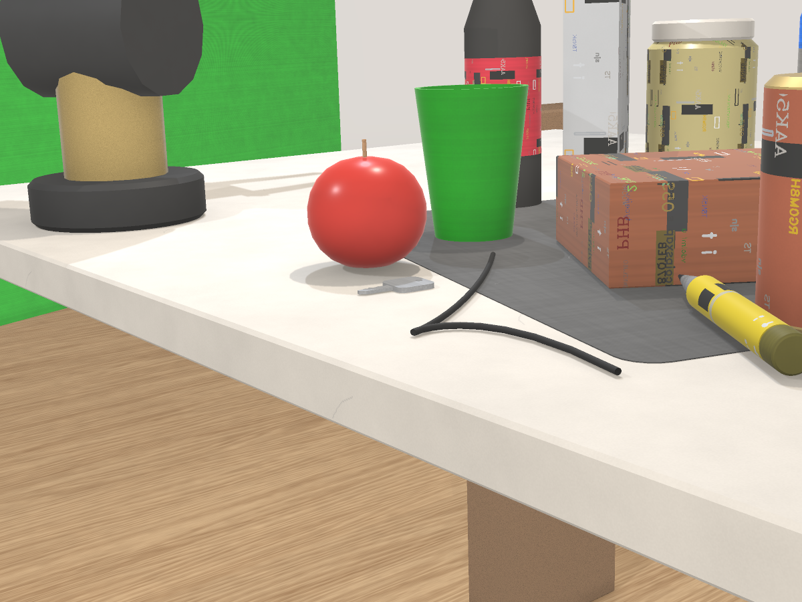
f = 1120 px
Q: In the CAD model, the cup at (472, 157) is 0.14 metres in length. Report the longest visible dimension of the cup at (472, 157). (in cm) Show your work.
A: Real span = 14.0 cm (as stated)
There's nothing to calculate: the length is 14.0 cm.
